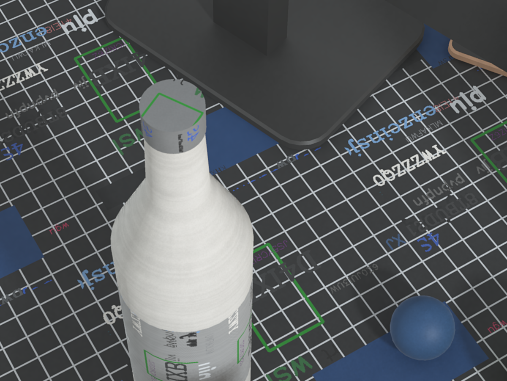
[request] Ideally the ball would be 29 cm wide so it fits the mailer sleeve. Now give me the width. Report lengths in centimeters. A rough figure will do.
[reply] About 4 cm
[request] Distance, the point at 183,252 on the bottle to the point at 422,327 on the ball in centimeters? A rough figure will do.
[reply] About 23 cm
